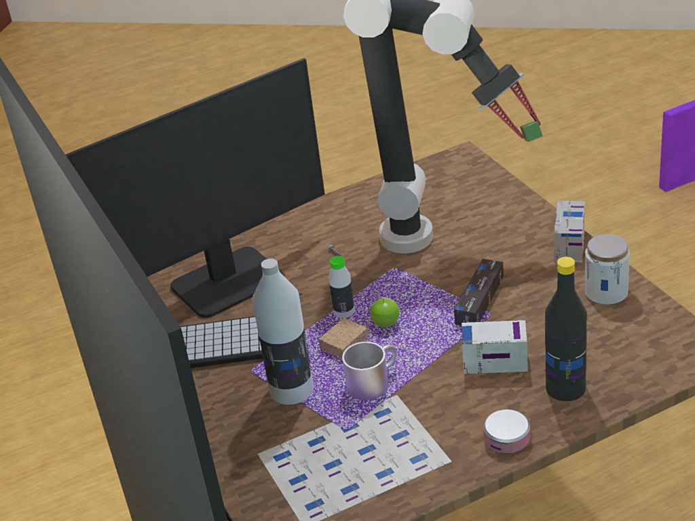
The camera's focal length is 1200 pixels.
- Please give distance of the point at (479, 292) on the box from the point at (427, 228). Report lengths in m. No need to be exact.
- 0.3 metres
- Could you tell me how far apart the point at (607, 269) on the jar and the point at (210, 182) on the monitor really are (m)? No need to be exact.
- 0.8 metres
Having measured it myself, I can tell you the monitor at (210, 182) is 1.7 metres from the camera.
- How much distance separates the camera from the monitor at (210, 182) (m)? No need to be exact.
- 1.7 metres
